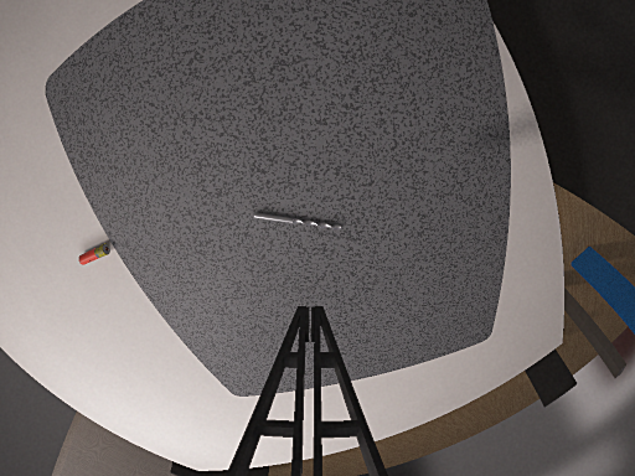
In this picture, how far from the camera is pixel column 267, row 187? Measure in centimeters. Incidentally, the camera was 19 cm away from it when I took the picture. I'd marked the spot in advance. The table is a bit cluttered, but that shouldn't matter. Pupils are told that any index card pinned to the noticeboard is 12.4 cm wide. 19 cm
